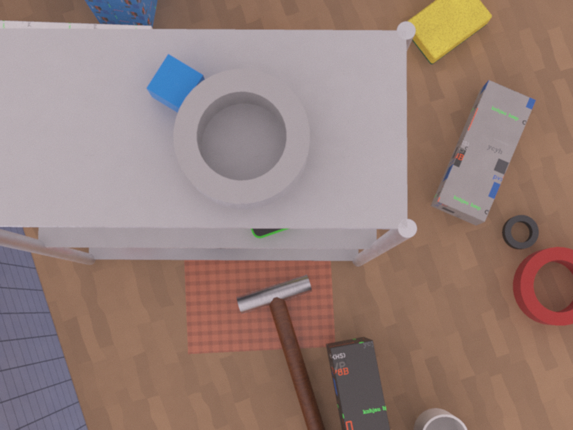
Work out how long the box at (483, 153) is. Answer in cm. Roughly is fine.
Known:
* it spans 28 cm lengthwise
28 cm
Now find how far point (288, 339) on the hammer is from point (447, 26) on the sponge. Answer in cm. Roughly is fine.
around 73 cm
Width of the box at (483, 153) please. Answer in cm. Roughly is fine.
around 11 cm
